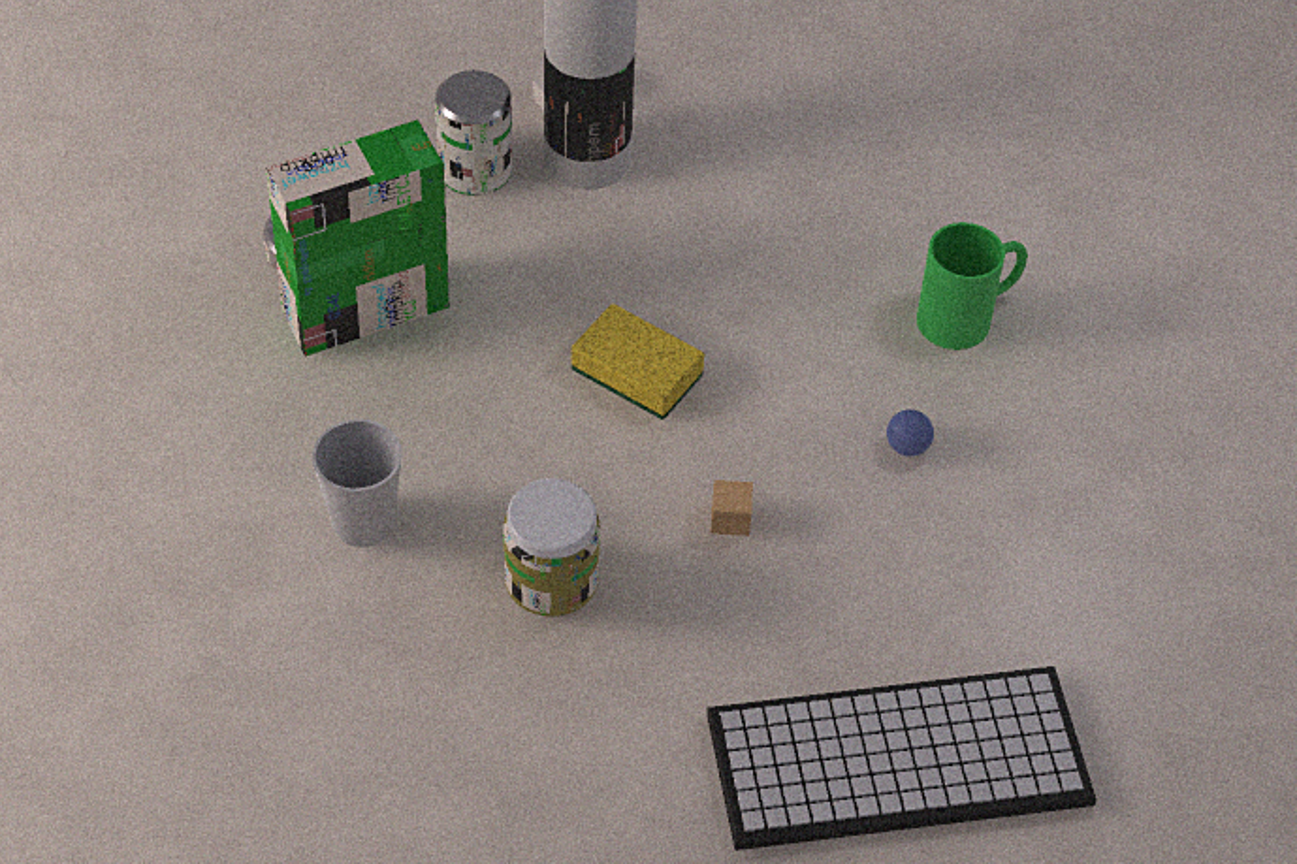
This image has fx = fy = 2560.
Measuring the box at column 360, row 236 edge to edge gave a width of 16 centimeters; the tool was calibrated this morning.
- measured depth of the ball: 230 centimeters
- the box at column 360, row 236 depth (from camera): 232 centimeters
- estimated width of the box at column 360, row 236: 16 centimeters
